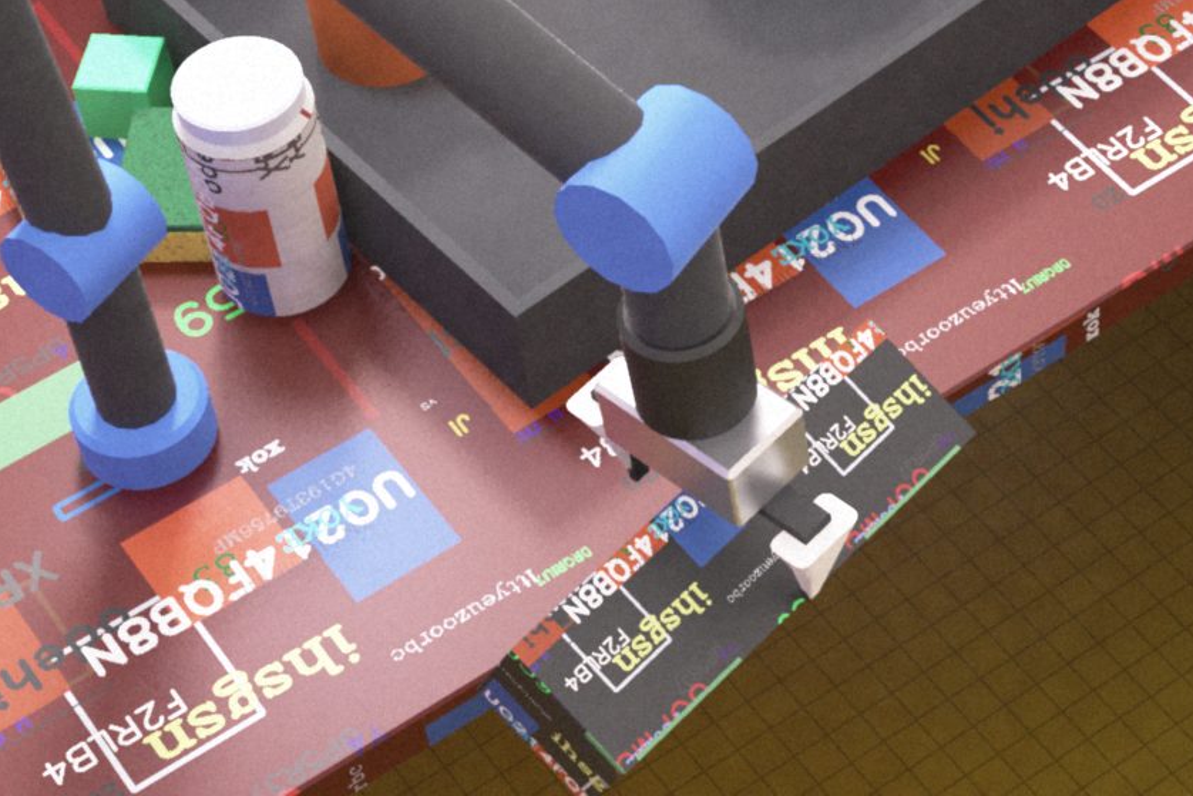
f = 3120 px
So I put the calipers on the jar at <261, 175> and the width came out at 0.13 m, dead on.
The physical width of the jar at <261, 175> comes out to 0.13 m.
